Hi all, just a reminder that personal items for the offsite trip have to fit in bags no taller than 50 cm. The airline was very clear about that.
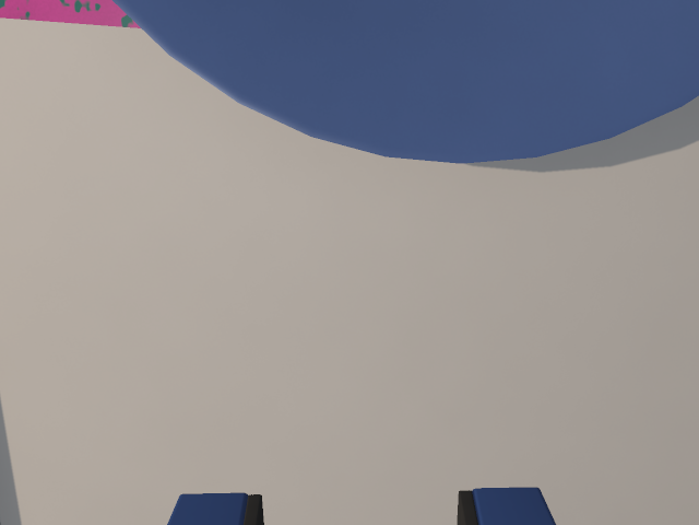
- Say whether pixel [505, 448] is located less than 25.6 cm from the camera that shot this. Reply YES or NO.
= NO
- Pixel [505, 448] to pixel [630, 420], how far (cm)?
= 4.9
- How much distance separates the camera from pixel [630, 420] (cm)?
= 31.1
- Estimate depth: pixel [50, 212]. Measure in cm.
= 27.8
